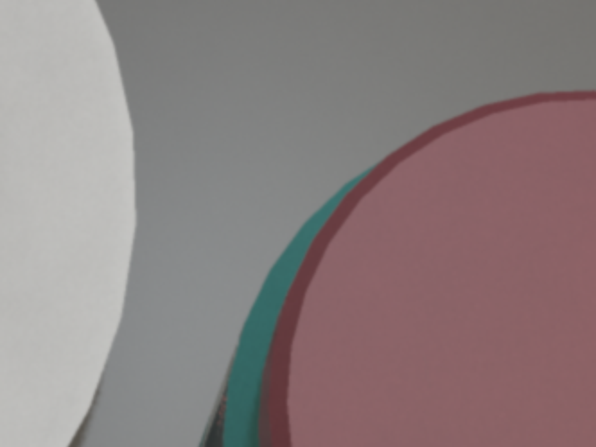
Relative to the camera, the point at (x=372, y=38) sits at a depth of 16.4 inches.
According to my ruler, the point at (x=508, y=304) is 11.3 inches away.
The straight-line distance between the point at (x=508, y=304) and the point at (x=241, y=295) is 4 inches.
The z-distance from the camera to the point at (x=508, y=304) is 11.3 inches.
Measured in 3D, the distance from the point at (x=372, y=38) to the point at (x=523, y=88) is 1 inch.
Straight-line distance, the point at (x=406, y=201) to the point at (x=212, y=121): 4.1 inches.
